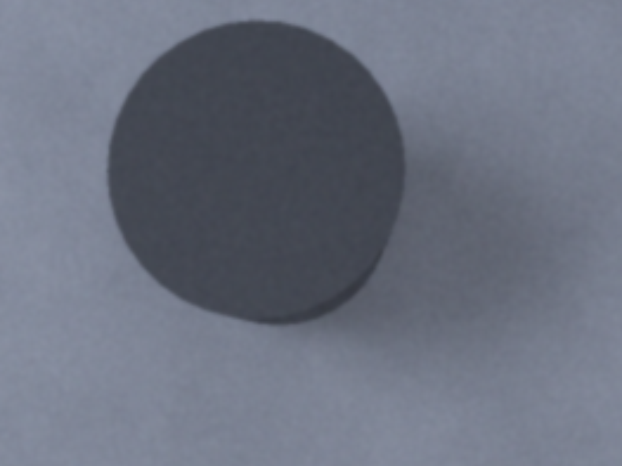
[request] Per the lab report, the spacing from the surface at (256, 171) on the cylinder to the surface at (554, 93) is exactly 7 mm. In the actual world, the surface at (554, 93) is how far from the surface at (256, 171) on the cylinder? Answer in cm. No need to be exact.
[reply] That 7 mm doesn't fit this picture. I'd estimate 7 cm.
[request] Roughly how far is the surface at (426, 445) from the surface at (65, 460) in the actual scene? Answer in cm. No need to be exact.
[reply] 6 cm
